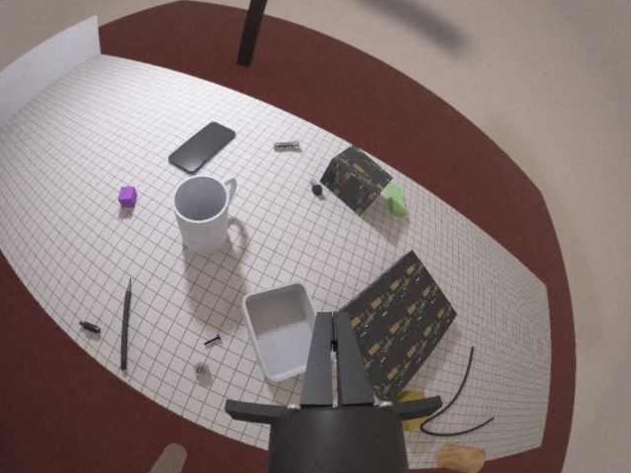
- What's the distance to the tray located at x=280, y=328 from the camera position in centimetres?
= 32.4
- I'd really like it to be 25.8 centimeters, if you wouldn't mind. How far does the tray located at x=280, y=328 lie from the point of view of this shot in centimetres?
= 32.4
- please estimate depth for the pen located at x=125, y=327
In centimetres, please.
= 24.2
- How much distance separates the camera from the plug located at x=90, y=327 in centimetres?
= 21.6
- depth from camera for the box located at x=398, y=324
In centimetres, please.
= 35.4
